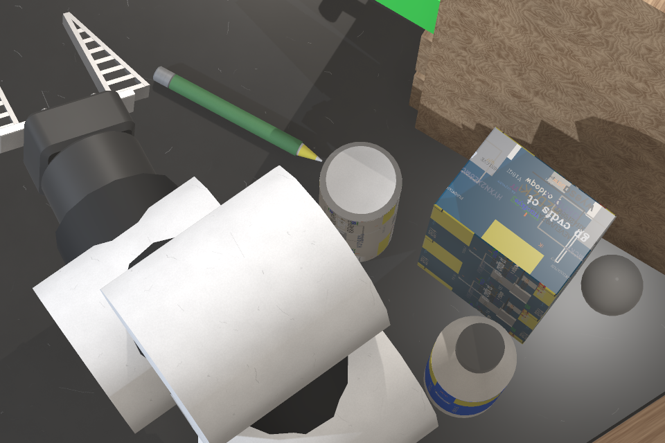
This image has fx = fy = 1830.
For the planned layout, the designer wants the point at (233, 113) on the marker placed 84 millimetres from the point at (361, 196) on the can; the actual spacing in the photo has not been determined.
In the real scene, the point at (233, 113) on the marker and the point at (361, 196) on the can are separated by 176 millimetres, point to point.
